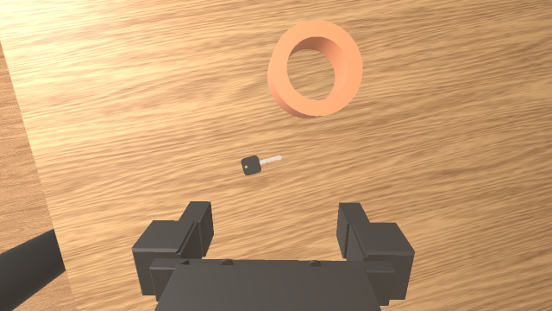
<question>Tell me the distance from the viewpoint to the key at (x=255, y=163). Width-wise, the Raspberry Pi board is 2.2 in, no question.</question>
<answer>14.8 in</answer>
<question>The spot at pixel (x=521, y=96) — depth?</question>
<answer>16.5 in</answer>
